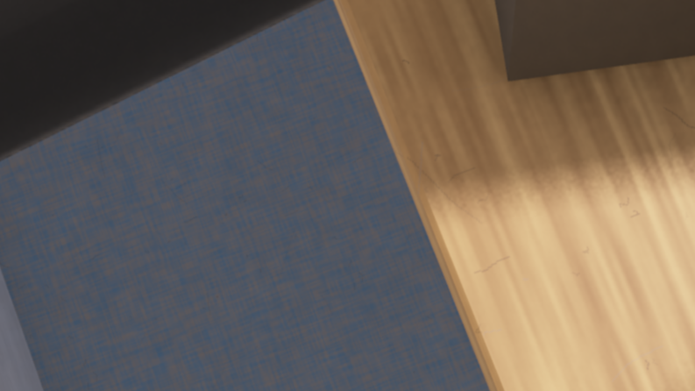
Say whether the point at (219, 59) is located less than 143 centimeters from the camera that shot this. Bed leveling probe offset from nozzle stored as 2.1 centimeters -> No
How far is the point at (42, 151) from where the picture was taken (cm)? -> Roughly 187.8 centimeters
